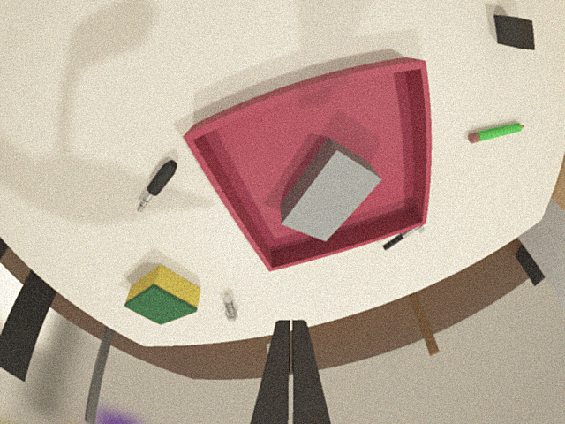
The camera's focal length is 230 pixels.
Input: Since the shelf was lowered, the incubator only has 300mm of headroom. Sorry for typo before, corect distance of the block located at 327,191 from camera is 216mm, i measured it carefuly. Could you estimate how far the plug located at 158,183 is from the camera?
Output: Roughly 220mm
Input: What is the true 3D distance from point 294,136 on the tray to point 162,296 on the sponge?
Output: Roughly 299mm
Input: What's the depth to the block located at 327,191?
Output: 216mm
